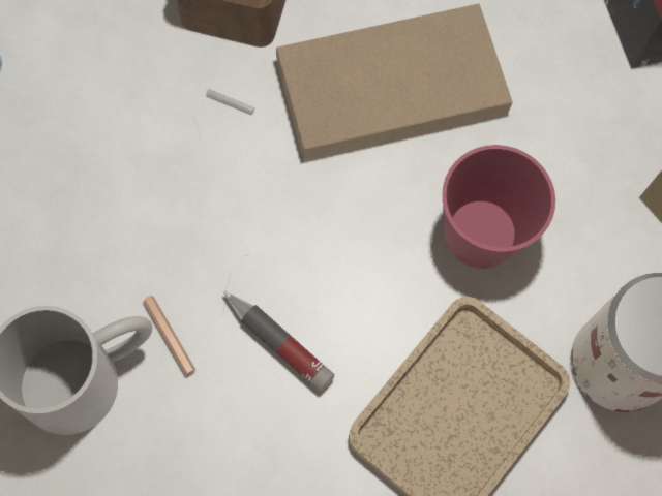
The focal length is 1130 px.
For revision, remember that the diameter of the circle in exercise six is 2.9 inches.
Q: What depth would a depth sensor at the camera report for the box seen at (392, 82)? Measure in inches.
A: Maybe 33.9 inches.
